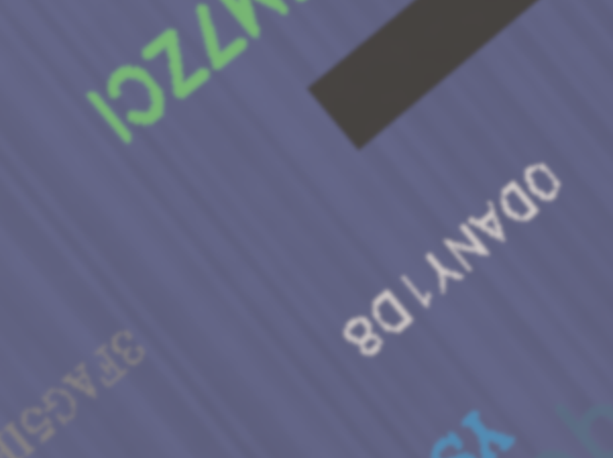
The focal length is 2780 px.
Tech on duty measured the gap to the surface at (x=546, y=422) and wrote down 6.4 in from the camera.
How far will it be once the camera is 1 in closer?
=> 5.4 in
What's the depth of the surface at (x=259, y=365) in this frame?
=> 6.3 in
